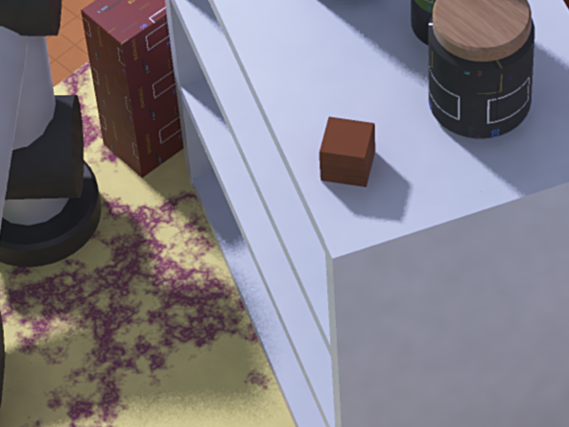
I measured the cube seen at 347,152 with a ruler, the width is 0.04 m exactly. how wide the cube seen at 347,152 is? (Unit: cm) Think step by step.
True span ≈ 4.0 cm (given)
Answer: 4.0 cm
